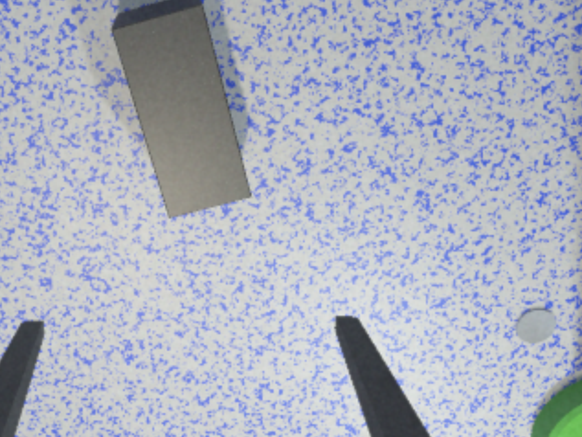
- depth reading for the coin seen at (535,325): 18.8 in
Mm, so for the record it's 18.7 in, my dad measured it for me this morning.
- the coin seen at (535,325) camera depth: 18.7 in
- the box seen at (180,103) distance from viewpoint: 12.6 in
